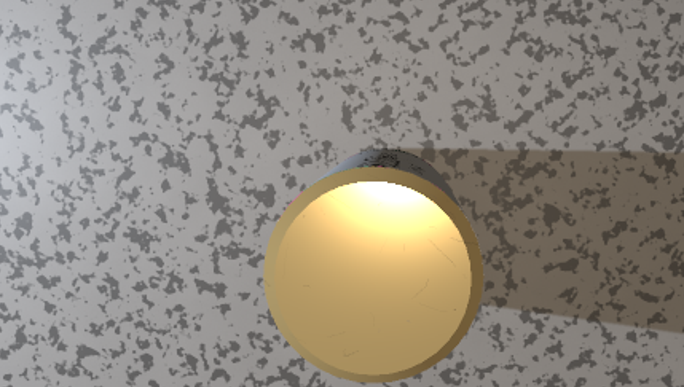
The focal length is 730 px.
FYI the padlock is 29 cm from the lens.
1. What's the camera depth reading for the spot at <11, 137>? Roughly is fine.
Approximately 35 cm
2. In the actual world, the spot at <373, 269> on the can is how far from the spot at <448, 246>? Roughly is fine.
Approximately 2 cm
